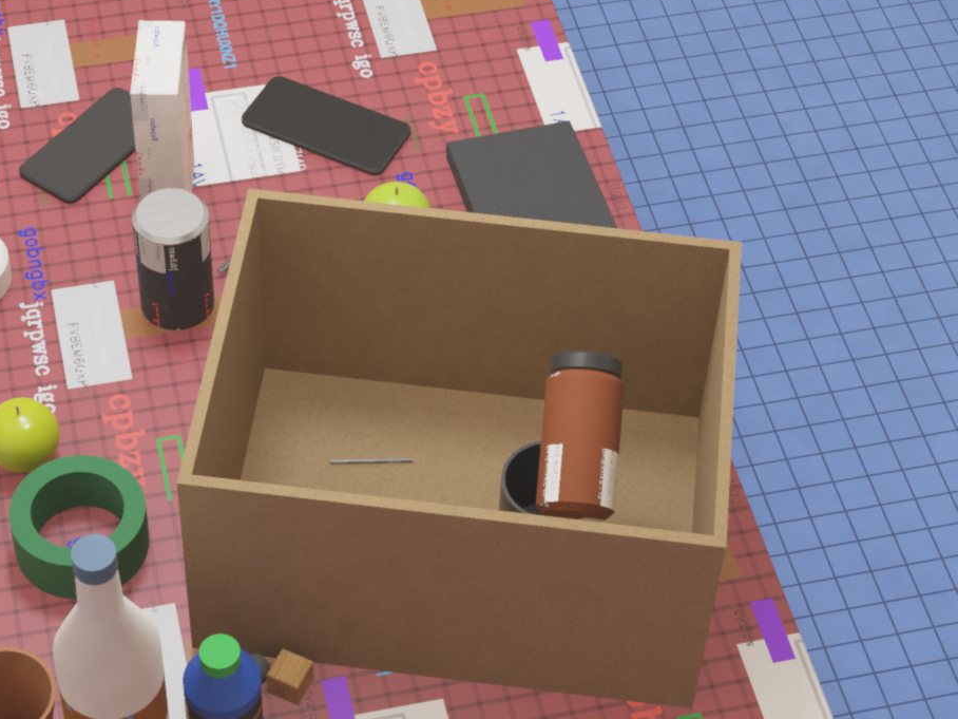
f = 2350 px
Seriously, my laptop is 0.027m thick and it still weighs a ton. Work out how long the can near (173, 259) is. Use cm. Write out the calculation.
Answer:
Depth ≈ 205.3 cm
Edges: (167, 189), (180, 329)
Span in pixels = √((180 - 167)² + (329 - 189)²) = 141 px
Real span = depth · span in pixels / focal length = 205.3 · 141 / 2350 = 12.3 cm
